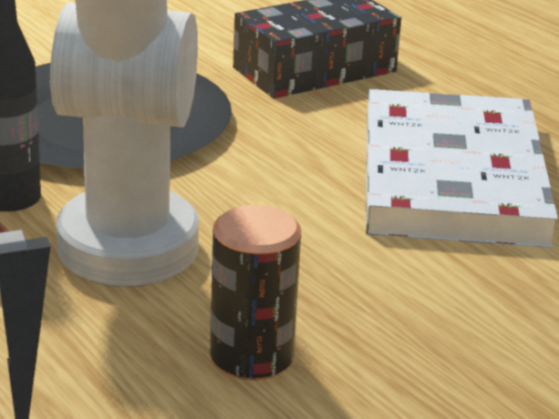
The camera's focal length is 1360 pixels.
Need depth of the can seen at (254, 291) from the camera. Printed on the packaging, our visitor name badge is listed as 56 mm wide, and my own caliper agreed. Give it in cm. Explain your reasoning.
True size ≈ 6.4 cm
Edge pixels: (211, 290), (297, 293)
Size in pixels = √((297 − 211)² + (293 − 290)²) = 86 px
Distance = focal length × true size / size in pixels = 1360 × 6.4 / 86 = 101.2 cm
